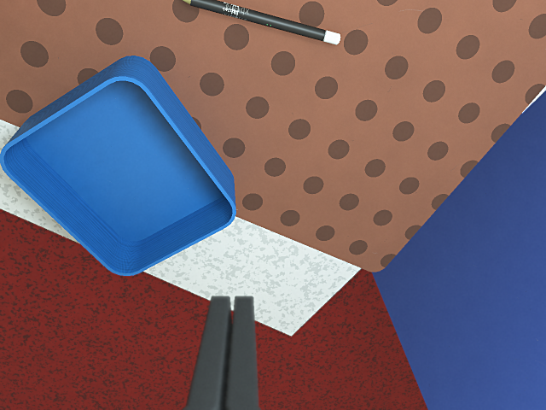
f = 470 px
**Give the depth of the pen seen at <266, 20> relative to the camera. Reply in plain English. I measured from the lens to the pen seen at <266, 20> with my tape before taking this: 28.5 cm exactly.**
28.5 cm.

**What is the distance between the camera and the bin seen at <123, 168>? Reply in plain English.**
33.5 cm.

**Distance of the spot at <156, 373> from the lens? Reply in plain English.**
The camera is 134.4 cm from the spot at <156, 373>.

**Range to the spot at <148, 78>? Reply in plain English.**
It's 27.9 cm away.

